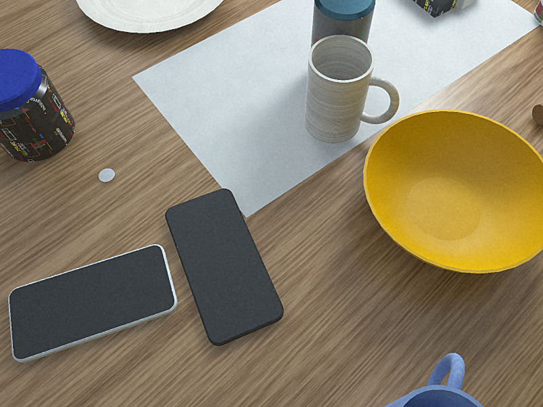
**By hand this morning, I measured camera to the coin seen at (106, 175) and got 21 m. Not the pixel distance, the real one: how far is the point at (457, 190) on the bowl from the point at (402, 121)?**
approximately 3.9 inches

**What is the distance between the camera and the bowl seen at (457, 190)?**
approximately 20.4 inches

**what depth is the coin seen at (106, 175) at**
That 21 m doesn't fit this picture. I'd estimate 21.2 inches.

